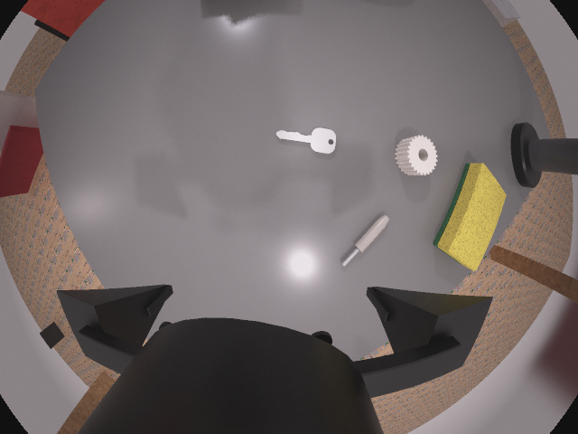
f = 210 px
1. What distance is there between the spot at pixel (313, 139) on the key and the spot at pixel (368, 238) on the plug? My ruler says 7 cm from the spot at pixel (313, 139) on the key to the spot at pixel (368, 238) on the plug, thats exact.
7 cm
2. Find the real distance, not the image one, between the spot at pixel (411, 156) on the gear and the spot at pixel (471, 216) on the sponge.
about 7 cm
